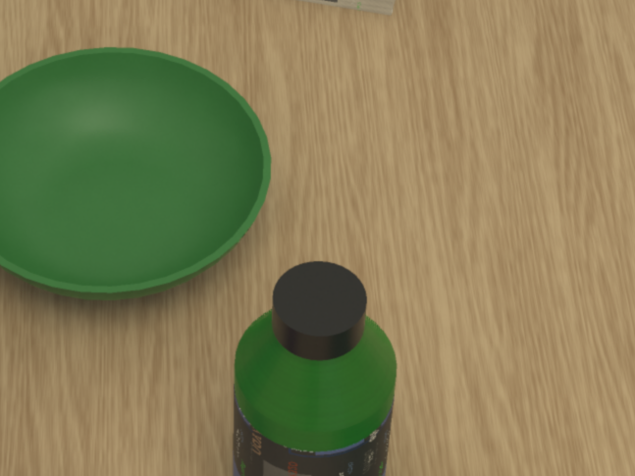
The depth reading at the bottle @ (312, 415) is 655 mm.
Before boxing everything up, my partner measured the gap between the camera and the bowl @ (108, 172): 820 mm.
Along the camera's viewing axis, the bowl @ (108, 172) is 820 mm out.
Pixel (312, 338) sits 634 mm from the camera.
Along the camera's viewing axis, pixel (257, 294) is 789 mm out.
